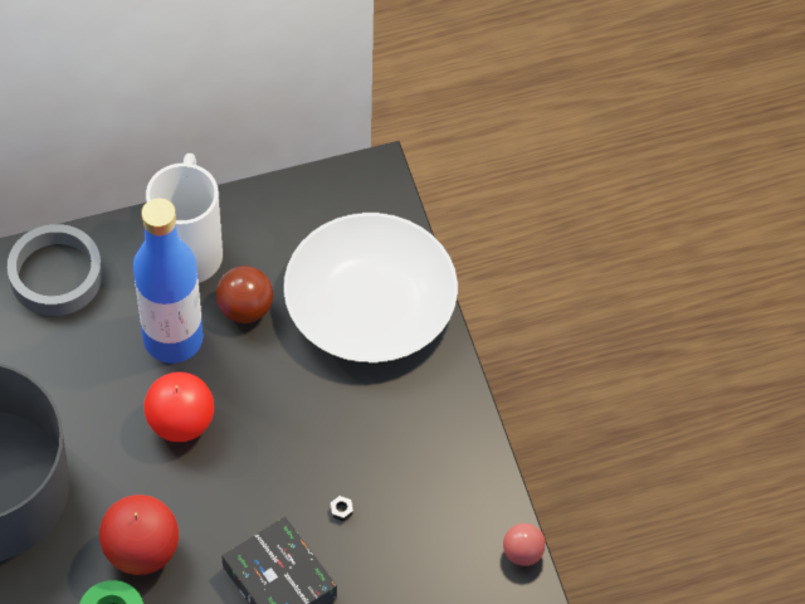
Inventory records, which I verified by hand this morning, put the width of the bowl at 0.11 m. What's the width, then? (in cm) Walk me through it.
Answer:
True size: about 11.0 cm (from the question)
There's nothing to calculate: the width is 11.0 cm.
